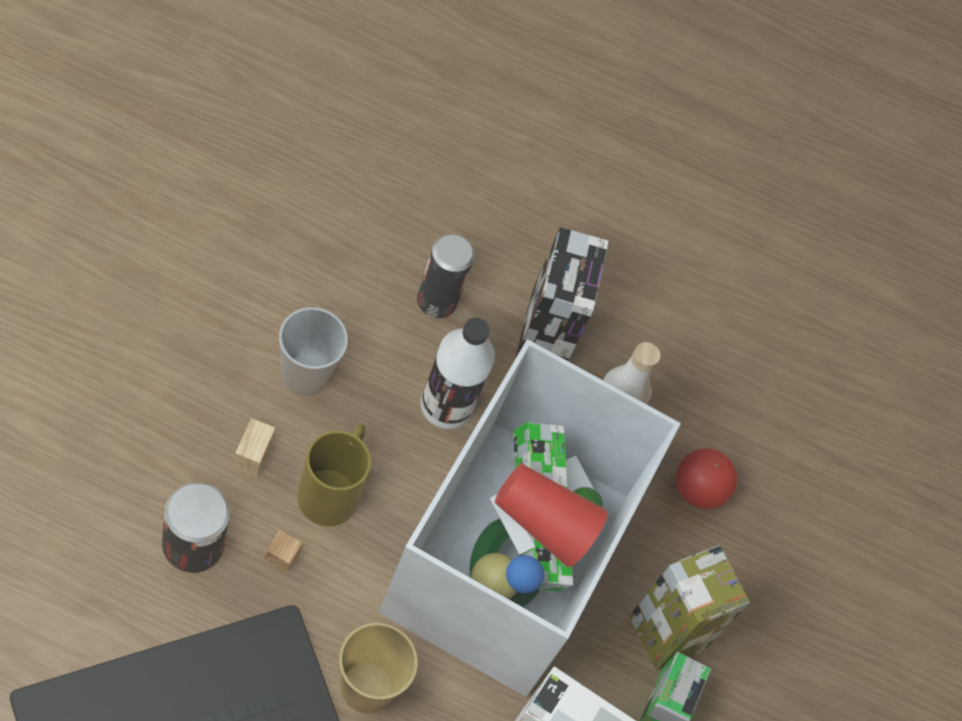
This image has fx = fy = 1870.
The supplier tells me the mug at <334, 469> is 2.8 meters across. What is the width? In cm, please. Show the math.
2.8 meters can't be right, so I'll go by the picture.
Distance from the camera ≈ 225.5 cm
Edge pixels: (304, 465), (366, 480)
Span in the image = √((366 - 304)² + (480 - 465)²) = 64 px
True span = distance from the camera × span in the image / focal length = 225.5 × 64 / 1870 = 7.7 cm
